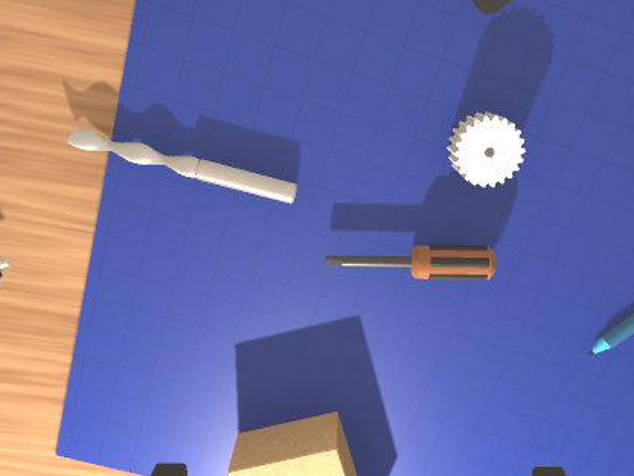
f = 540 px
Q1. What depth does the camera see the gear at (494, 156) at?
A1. 296mm

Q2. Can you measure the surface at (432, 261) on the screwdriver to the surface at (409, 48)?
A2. 121mm

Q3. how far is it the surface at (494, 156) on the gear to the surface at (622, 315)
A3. 150mm

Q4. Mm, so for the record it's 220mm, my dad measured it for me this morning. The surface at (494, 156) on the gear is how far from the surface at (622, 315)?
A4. 220mm

